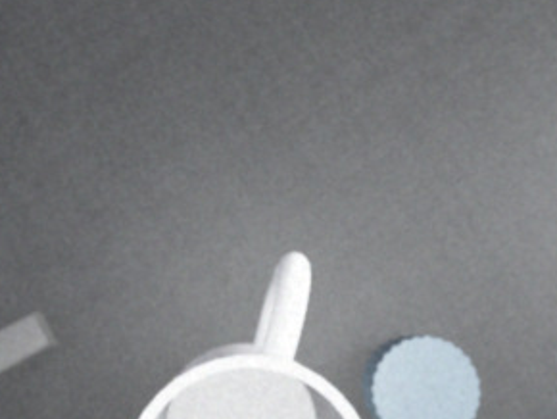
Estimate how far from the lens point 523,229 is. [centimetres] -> Approximately 26.3 cm
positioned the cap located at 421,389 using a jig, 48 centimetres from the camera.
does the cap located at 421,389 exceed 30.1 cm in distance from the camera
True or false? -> True
